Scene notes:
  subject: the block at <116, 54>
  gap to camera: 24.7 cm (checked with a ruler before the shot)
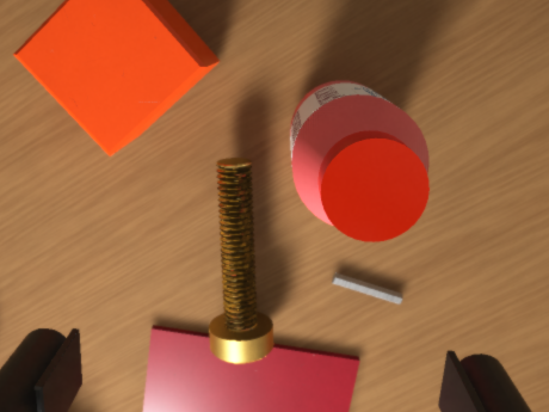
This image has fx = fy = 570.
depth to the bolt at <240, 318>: 31.9 cm
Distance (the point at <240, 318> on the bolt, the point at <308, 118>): 13.2 cm
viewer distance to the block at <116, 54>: 24.7 cm
